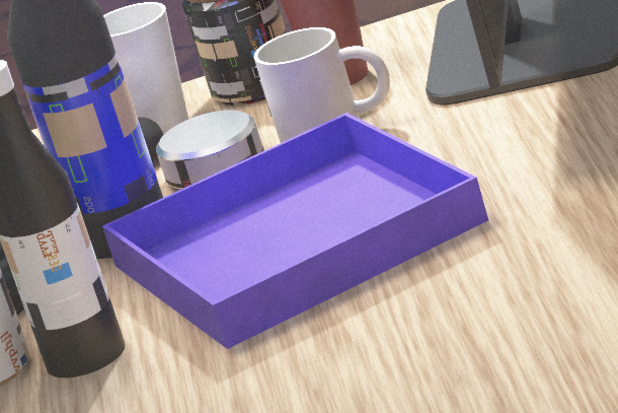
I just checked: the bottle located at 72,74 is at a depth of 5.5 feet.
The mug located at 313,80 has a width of 0.3 feet.
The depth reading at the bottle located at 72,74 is 5.5 feet.
